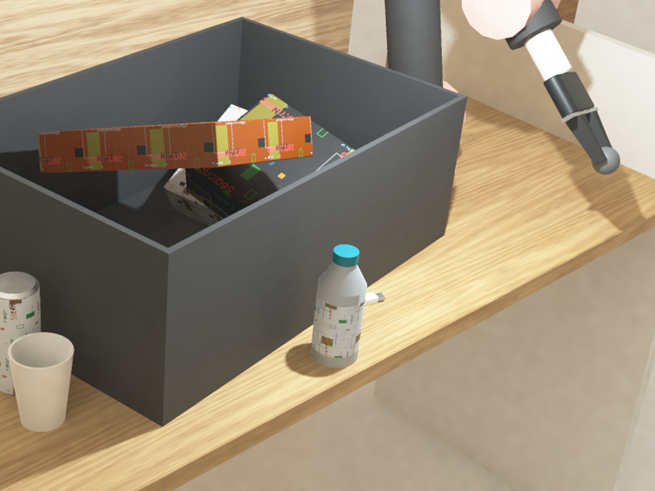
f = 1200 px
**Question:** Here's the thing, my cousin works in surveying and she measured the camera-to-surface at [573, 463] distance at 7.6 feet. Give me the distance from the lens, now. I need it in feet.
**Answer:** 7.6

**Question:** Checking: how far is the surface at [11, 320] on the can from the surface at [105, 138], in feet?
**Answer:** 0.9

